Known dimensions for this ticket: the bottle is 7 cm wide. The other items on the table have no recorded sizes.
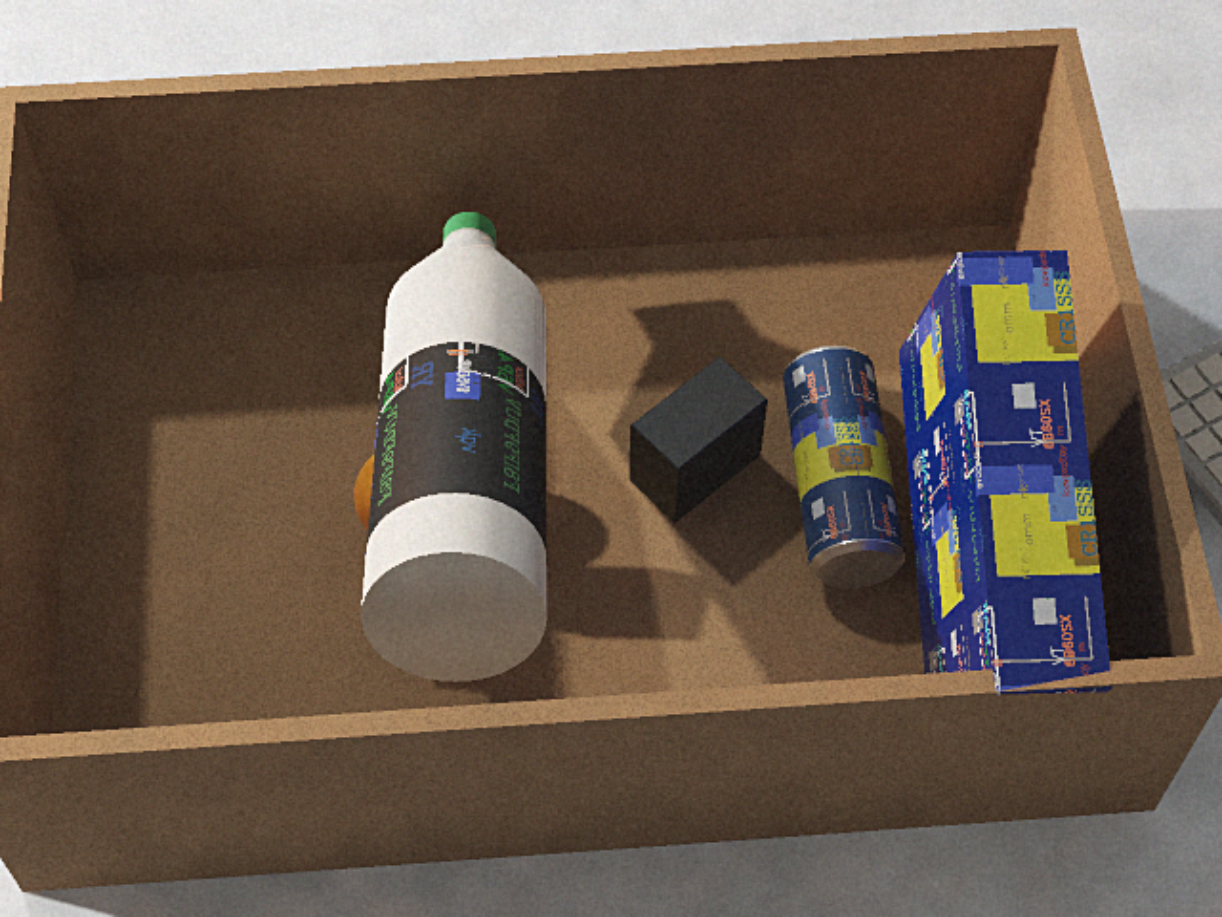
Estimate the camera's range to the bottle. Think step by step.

Actual size: about 7.0 cm (from the question)
Edge pixels: (375, 447), (545, 447)
Apparent size = 545 - 375 = 170 px
Focal length: about 2200 px
Depth = focal length * actual size / apparent size = 2200 * 7.0 / 170 = 90.6 cm
